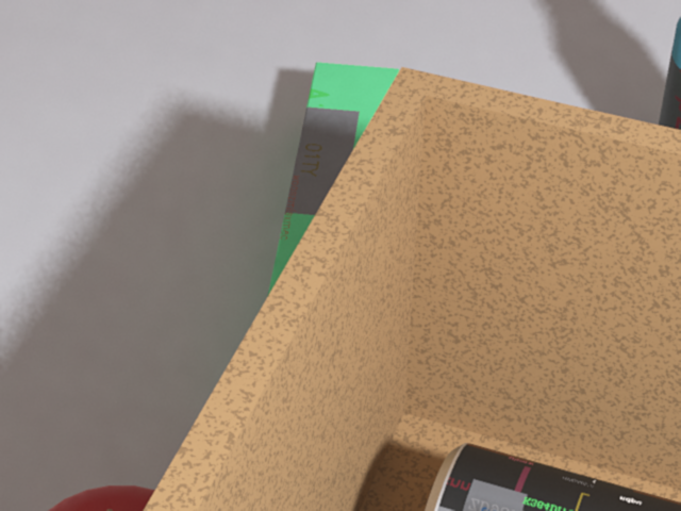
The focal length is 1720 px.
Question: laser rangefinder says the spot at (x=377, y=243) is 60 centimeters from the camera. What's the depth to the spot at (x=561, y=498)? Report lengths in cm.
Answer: 60.8 centimeters

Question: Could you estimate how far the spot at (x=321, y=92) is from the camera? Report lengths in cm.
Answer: 83.8 centimeters

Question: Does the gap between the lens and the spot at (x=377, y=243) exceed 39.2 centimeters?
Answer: Yes

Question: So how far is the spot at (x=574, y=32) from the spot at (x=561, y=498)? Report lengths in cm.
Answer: 40 centimeters

